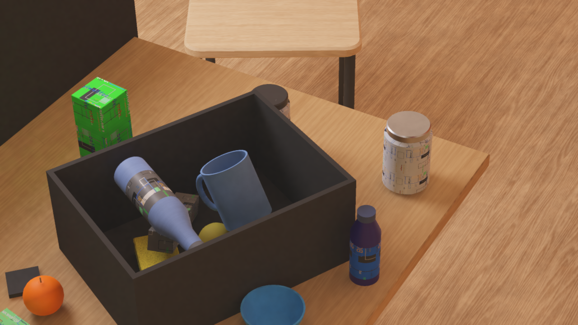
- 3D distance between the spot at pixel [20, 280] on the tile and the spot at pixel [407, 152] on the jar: 0.69 meters.
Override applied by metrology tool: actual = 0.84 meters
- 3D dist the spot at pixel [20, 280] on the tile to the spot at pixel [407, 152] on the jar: 0.84 meters.
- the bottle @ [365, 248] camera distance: 2.44 meters.
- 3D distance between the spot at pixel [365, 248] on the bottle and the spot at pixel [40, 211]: 0.73 meters.
